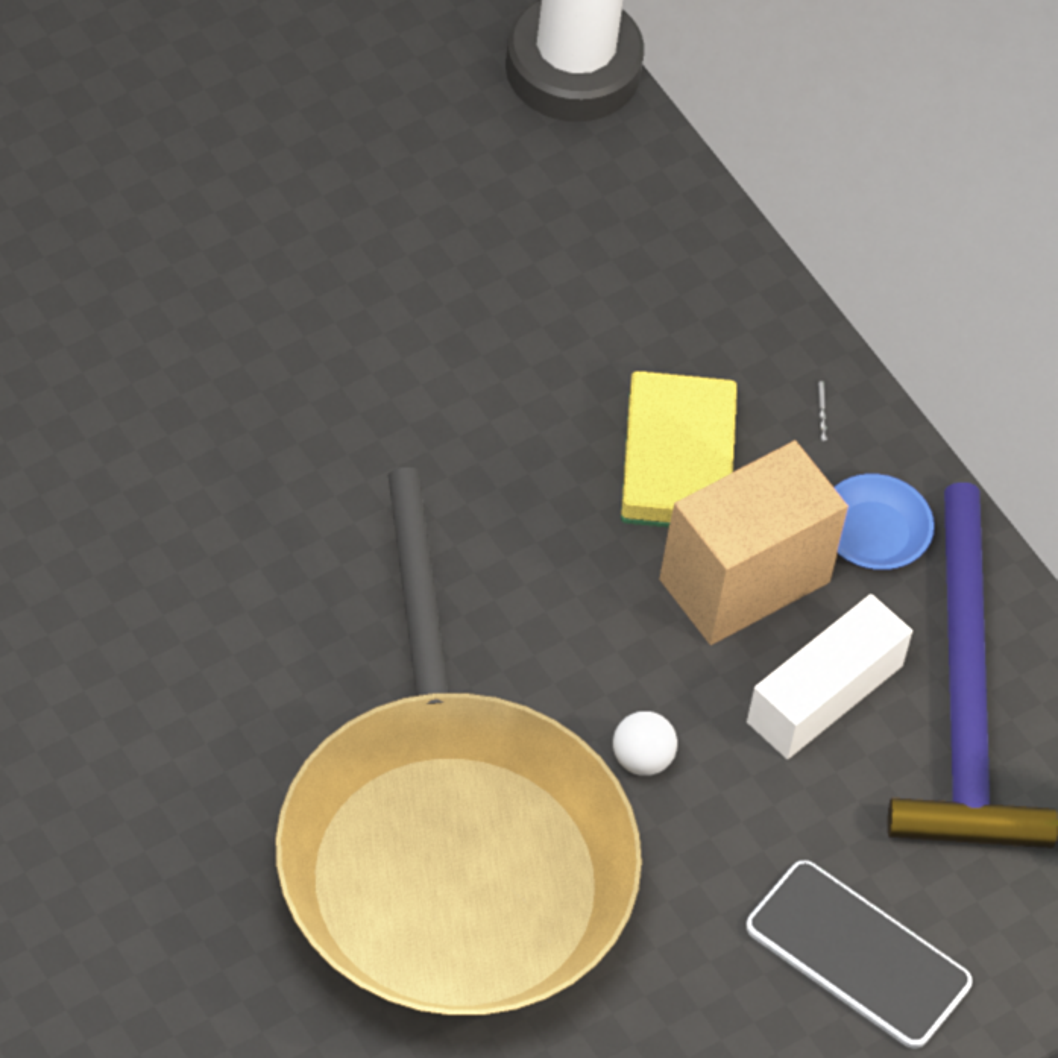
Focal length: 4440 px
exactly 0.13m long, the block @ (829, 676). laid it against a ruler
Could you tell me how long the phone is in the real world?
0.15m
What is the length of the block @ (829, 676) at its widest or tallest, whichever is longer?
0.13m
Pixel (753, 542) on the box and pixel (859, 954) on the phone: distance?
0.3m
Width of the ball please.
0.04m
